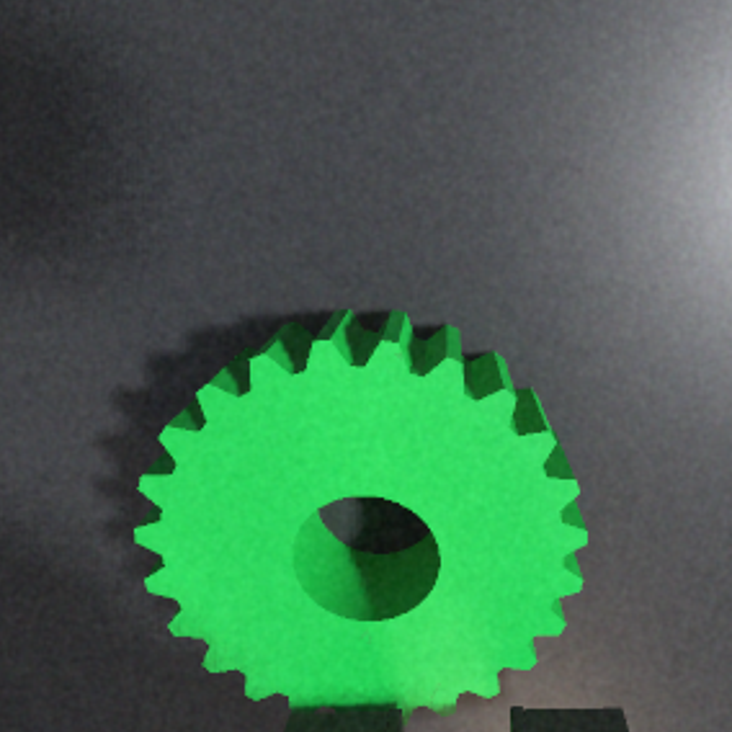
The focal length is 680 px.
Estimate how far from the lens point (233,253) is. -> about 88 mm
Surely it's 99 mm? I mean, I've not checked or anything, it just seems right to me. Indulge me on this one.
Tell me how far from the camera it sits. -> about 88 mm
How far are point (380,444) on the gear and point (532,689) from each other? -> about 57 mm
